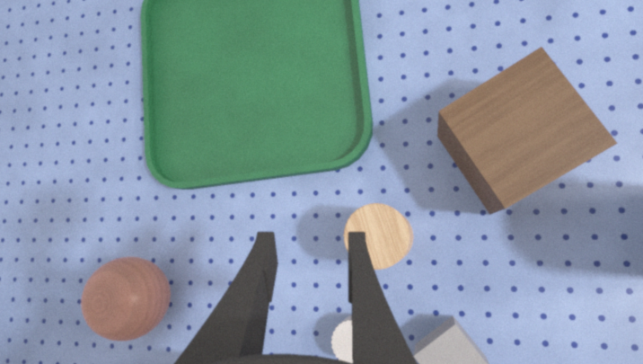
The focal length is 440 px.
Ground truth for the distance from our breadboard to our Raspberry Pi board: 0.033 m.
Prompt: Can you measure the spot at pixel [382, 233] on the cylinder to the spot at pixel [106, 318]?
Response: 0.184 m

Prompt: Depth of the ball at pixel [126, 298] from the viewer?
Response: 0.286 m

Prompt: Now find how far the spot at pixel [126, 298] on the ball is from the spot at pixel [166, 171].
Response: 0.102 m

